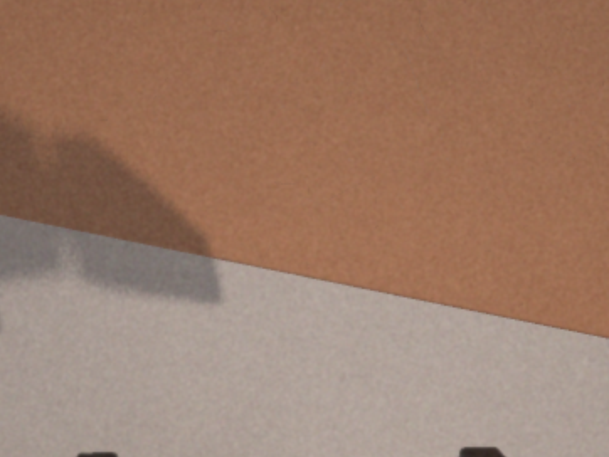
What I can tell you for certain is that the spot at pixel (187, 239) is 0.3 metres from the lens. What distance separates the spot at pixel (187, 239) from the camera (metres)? 0.3
